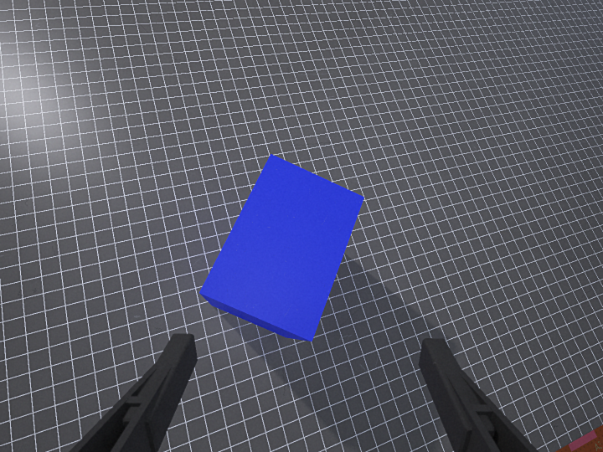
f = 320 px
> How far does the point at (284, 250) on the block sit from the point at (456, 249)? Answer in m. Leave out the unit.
0.198
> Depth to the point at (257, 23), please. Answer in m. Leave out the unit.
0.334
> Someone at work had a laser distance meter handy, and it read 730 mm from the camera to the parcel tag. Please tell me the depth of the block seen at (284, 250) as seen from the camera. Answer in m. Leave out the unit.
0.173
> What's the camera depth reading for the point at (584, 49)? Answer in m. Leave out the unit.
0.427
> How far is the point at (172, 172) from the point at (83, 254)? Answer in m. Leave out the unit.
0.09
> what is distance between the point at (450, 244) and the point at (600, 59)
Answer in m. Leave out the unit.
0.373
